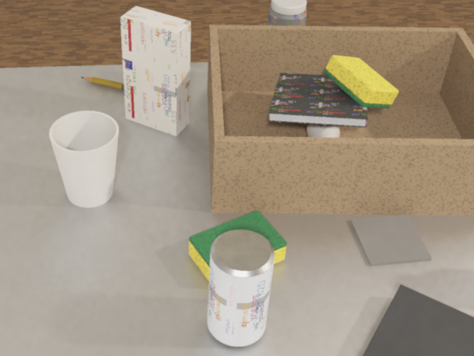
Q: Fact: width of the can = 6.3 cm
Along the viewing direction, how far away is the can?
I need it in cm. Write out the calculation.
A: Real size = 6.3 cm (given)
Endpoints: (209, 286), (270, 289)
Size in pixels = √((270 - 209)² + (289 - 286)²) = 61 px
Focal length ≈ 690 px
Distance from the camera = focal length · real size / size in pixels = 690 · 6.3 / 61 = 71.3 cm
